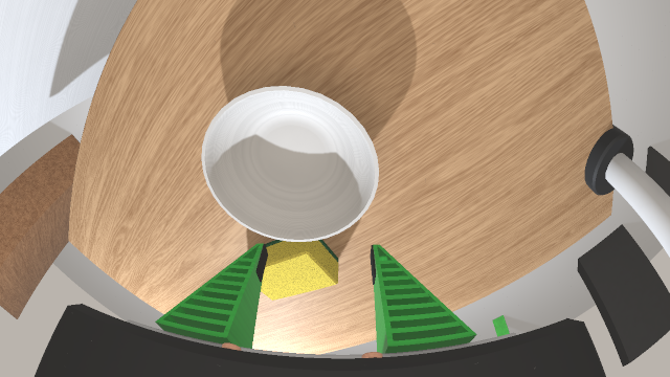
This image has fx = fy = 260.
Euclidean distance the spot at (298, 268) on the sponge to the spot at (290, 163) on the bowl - 11 centimeters
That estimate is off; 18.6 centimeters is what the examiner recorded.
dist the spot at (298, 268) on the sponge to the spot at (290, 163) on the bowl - 18.6 centimeters
